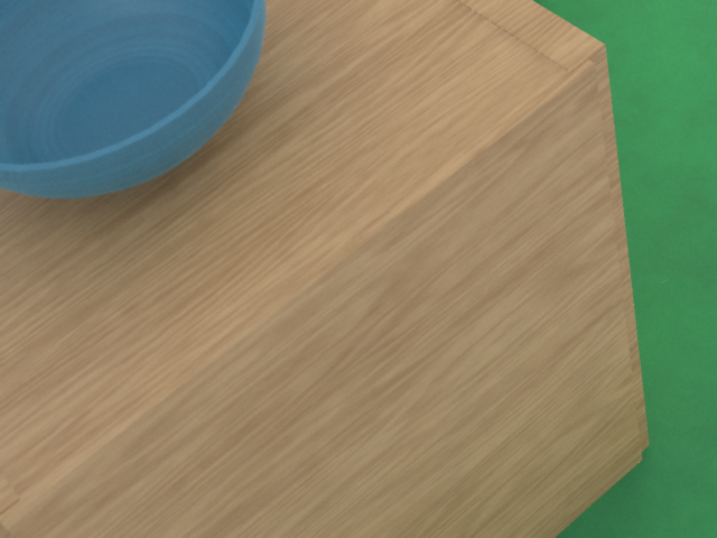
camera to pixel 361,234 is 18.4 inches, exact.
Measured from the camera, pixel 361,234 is 18.4 inches away.
